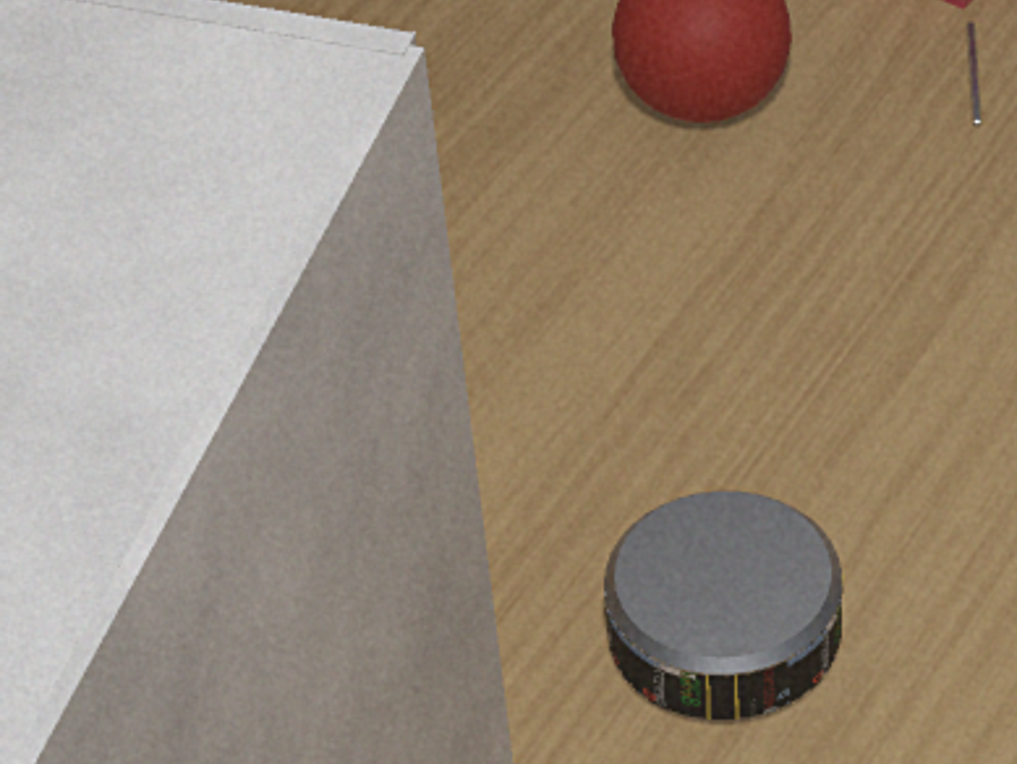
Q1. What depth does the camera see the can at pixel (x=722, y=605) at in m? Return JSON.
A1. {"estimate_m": 1.002}

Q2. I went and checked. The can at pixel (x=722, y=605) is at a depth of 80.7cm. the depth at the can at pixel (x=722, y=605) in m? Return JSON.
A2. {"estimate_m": 0.807}

